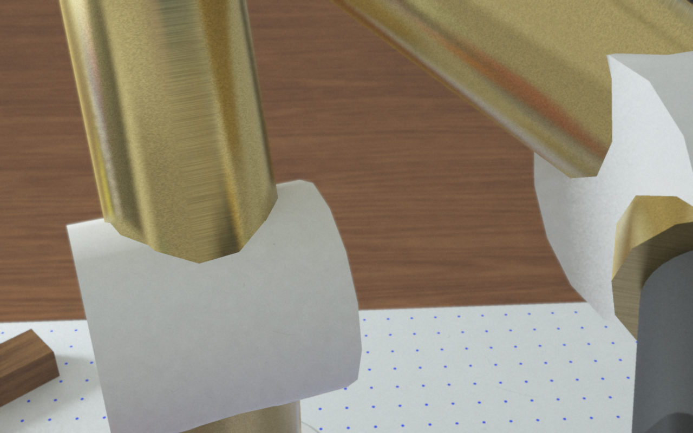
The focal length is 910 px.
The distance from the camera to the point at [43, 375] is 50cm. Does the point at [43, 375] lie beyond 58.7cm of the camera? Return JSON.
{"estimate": false}
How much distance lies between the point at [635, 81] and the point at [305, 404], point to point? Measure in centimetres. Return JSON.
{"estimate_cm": 29.7}
